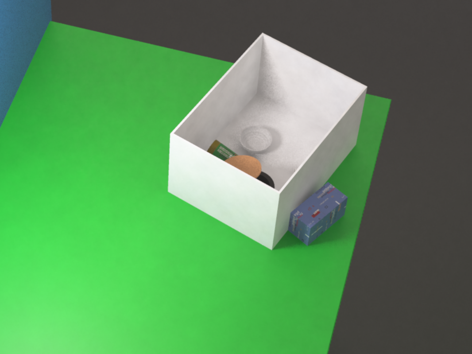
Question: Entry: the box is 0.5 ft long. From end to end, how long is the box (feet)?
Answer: 0.5 ft

